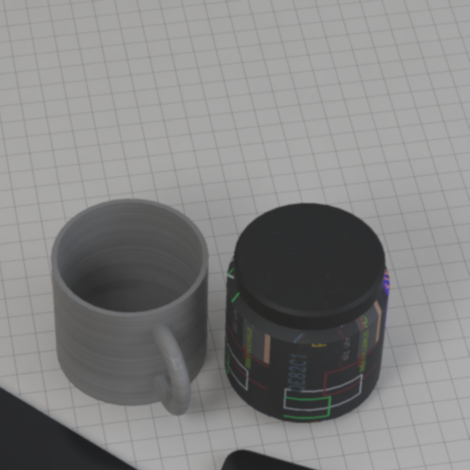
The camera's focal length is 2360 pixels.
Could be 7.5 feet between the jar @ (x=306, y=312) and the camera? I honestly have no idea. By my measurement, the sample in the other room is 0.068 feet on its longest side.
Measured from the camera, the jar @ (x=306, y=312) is 4 feet away.
